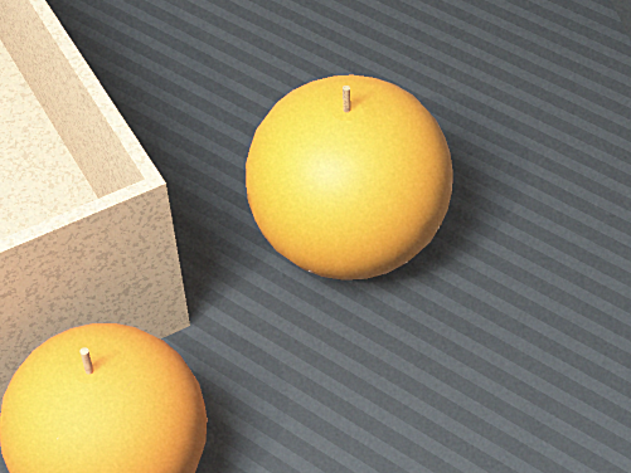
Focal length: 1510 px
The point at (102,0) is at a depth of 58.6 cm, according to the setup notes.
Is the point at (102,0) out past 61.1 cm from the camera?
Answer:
no
